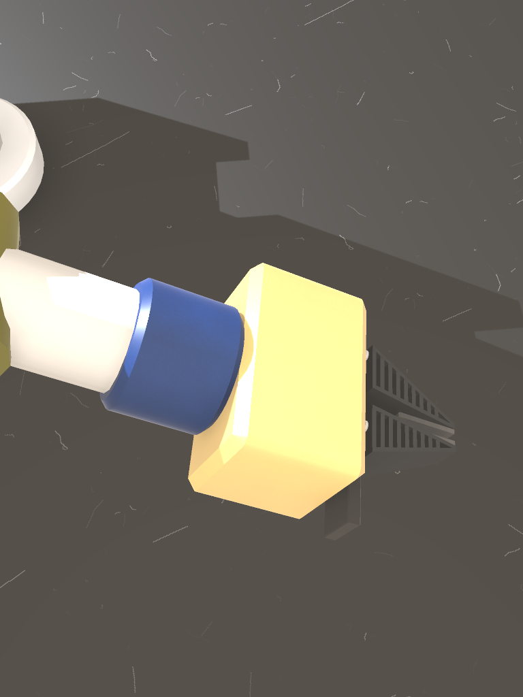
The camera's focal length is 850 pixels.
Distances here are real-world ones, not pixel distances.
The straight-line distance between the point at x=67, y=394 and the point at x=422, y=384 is 253 millimetres.
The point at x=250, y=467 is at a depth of 321 millimetres.
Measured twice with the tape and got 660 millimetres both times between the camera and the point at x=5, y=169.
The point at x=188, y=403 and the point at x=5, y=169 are 412 millimetres apart.
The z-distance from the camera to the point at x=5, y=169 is 660 millimetres.
